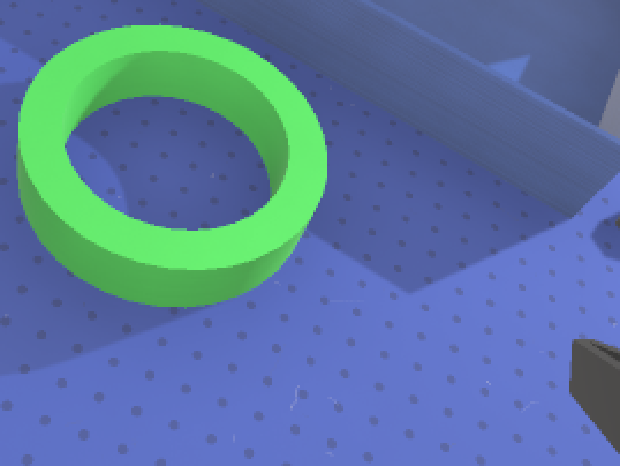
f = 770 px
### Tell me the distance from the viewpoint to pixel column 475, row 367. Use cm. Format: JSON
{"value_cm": 26.5}

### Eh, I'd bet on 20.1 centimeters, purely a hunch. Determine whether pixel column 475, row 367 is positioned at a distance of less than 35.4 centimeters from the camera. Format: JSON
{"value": true}

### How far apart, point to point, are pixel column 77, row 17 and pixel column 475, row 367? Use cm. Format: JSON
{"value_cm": 19.9}

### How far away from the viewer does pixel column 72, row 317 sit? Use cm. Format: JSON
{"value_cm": 22.9}

